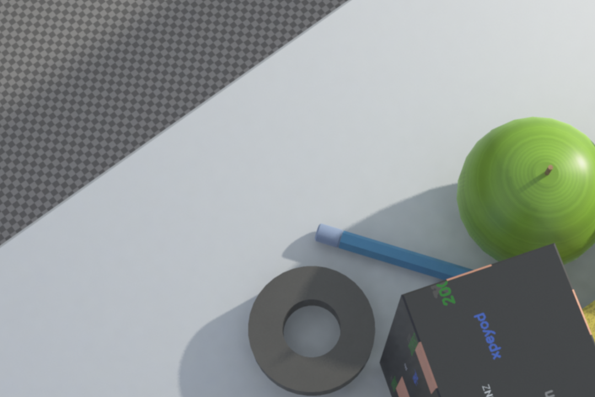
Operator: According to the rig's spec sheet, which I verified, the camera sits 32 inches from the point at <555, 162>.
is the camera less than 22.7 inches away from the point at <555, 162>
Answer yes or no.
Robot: No.
